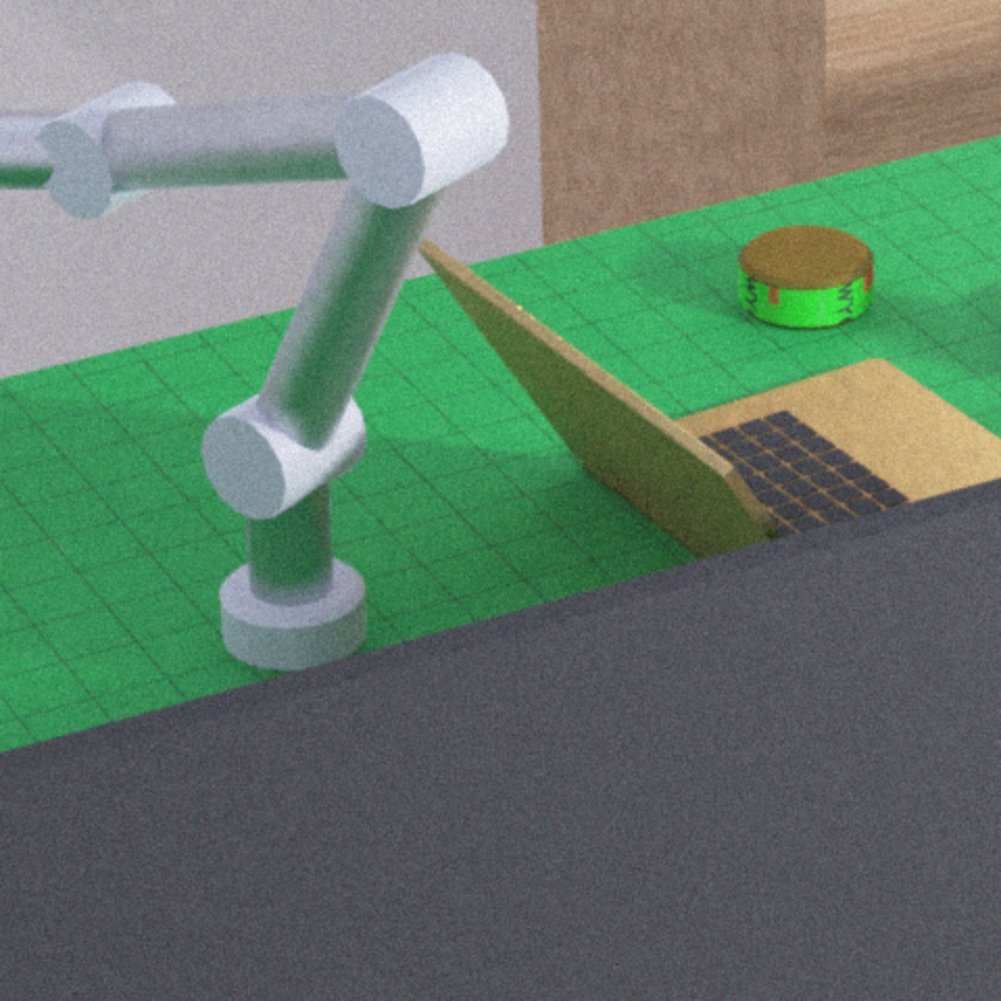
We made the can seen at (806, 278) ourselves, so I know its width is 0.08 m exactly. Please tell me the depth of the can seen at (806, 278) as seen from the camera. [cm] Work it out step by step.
Physical size = 8.0 cm (as stated)
Edge pixels: (739, 278), (872, 278)
Apparent size = 872 - 739 = 133 px
Focal length ≈ 5070 px
Depth = focal length · physical size / apparent size = 5070 · 8.0 / 133 = 305.0 cm
